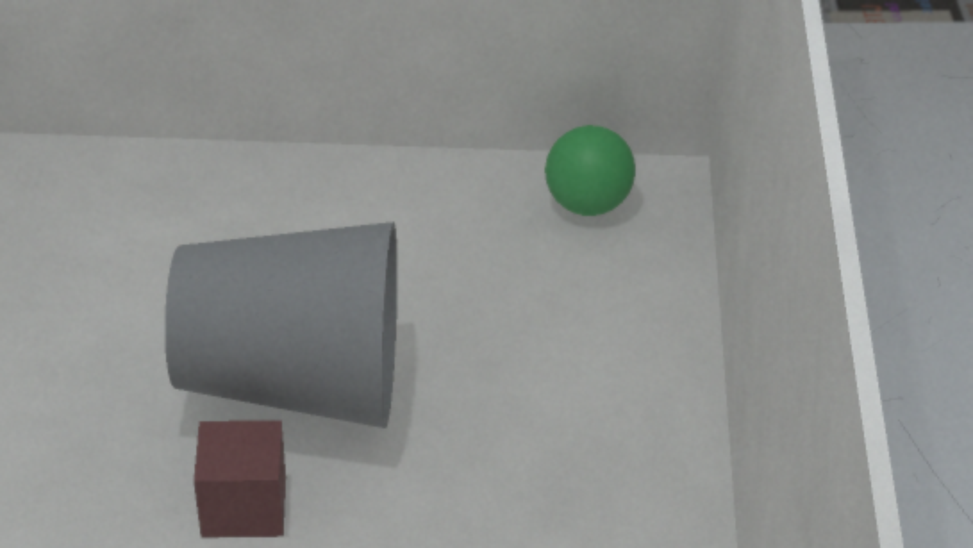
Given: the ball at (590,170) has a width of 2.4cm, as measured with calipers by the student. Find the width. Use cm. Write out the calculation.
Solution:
Physical size ≈ 2.4 cm (your figure)
There's nothing to calculate: the width is 2.4 cm.
